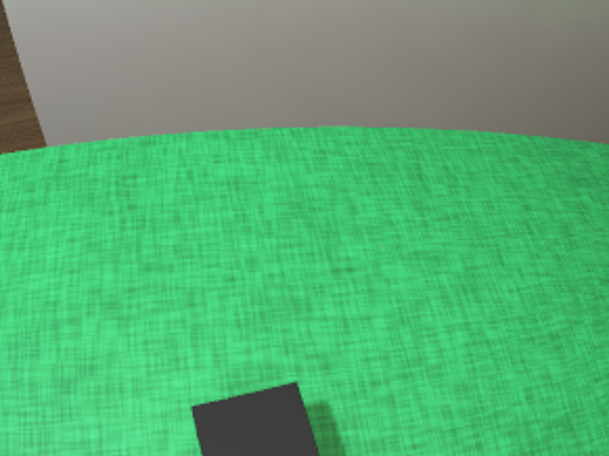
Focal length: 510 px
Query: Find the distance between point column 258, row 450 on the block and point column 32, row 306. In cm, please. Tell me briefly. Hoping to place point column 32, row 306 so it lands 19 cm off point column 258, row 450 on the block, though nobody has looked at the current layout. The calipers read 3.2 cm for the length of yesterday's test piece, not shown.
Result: Estimated: 14.5 cm.
